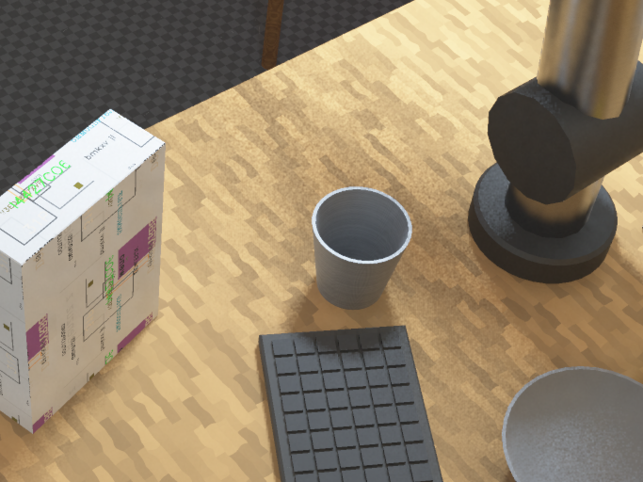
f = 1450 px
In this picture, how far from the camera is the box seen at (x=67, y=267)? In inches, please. Approx. 42.2 in
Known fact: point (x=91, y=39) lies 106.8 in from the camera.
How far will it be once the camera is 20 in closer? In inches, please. 86.8 in
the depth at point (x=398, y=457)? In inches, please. Approx. 46.4 in
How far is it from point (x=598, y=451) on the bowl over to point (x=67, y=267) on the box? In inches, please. Approx. 18.6 in
